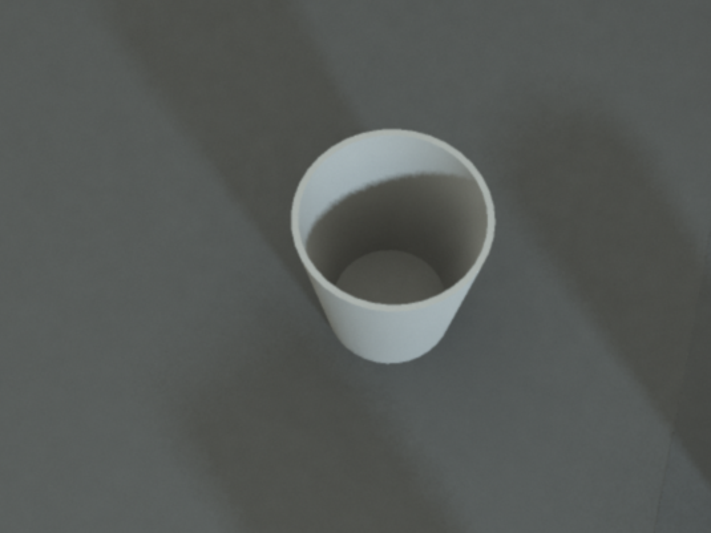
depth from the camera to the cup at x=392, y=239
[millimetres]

708 mm

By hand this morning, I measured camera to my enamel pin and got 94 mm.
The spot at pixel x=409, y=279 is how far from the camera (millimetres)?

709 mm

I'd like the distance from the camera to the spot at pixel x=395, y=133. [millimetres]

639 mm

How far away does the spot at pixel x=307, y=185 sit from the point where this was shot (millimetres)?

630 mm

